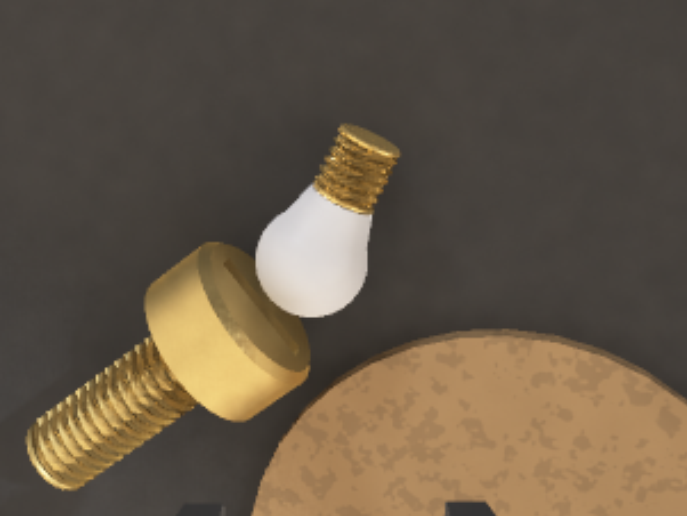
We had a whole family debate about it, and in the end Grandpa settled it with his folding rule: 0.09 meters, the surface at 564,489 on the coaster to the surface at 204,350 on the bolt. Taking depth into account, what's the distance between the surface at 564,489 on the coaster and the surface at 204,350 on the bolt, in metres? 0.09
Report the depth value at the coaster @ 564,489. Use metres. 0.22
